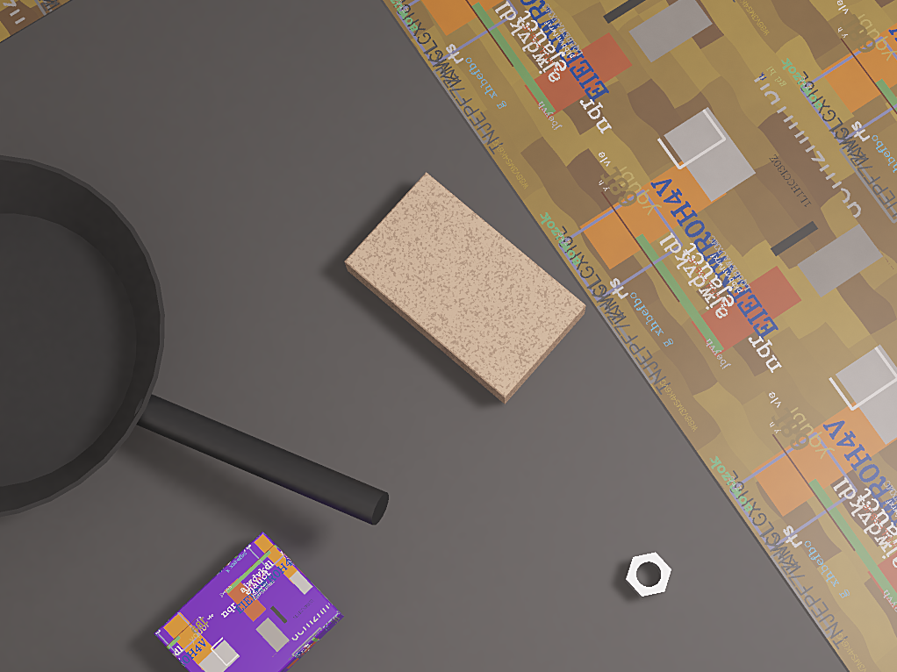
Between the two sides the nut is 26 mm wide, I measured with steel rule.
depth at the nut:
1089 mm
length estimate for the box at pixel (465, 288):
142 mm
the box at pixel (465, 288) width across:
84 mm
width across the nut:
26 mm
